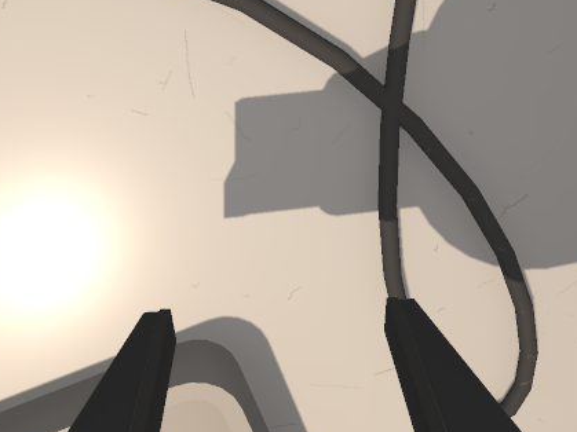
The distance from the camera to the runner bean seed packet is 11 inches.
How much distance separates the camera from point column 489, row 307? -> roughly 6.4 inches
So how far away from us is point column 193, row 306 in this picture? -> roughly 5.9 inches
